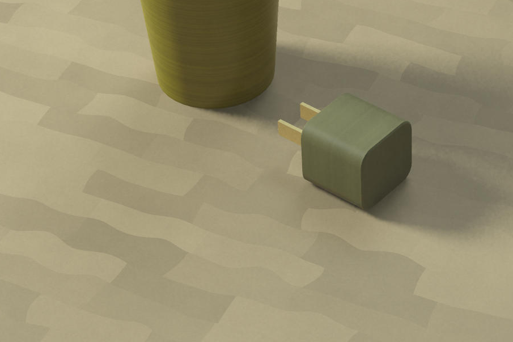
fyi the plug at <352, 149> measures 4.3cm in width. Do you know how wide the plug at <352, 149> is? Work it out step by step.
True span = 4.3 cm (as stated)
So the width is 4.3 cm.
